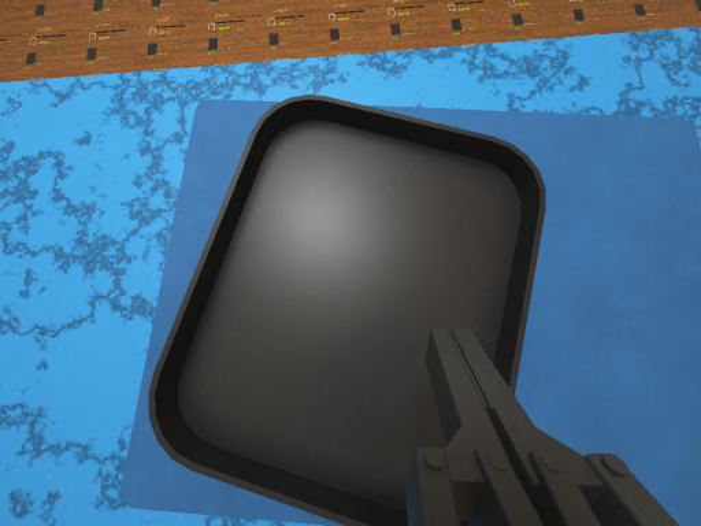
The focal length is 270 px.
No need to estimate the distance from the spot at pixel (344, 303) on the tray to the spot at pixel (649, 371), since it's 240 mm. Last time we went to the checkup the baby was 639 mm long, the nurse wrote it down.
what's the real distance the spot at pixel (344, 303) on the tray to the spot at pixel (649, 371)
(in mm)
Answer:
240 mm
